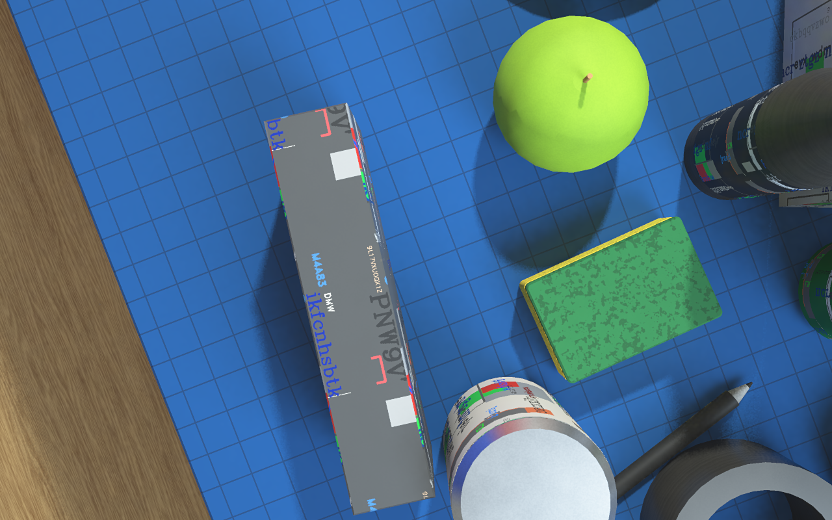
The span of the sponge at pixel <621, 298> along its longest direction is 9.4 centimetres.
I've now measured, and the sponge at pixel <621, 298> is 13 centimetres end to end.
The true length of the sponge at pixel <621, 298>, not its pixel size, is 13 centimetres.
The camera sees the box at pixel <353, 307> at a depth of 48 centimetres.
